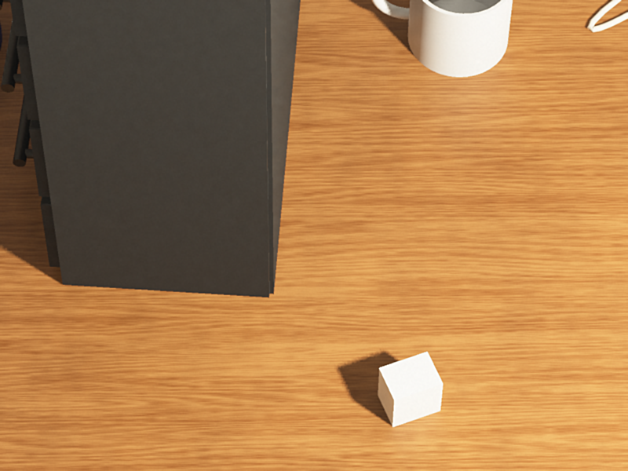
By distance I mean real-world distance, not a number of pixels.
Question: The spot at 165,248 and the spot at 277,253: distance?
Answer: About 0.11 metres

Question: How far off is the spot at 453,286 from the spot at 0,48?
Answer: About 0.46 metres

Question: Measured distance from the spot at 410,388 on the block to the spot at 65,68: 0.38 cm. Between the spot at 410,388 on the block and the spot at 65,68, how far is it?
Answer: 0.38 cm can't be right. It looks like about 0.38 metres.

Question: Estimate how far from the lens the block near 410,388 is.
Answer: About 1.96 metres

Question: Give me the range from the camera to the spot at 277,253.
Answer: About 2.07 metres

